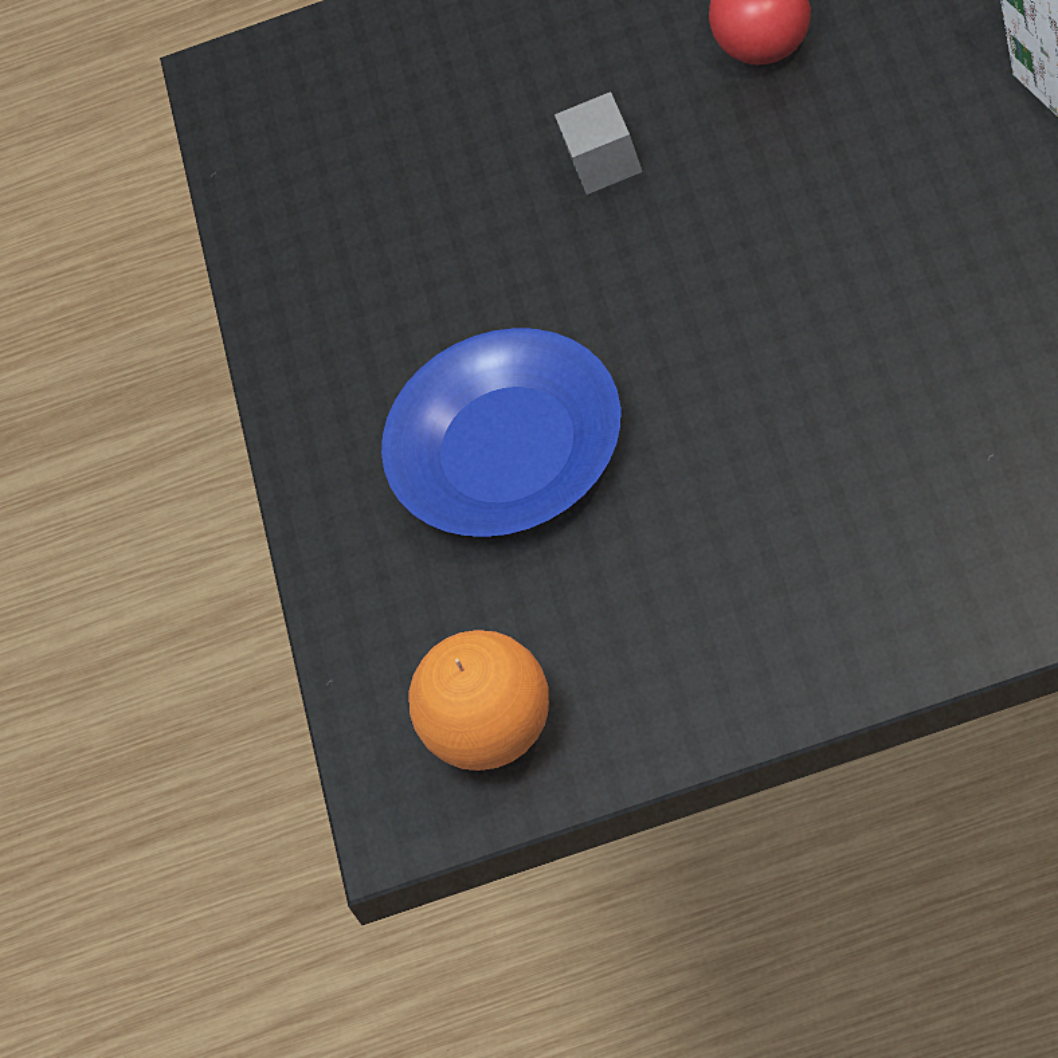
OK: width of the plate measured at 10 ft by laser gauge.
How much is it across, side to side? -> It looks closer to 0.5 ft, so I'd double-check that 10 ft.
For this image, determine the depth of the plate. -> Roughly 5.8 ft from the viewpoint.
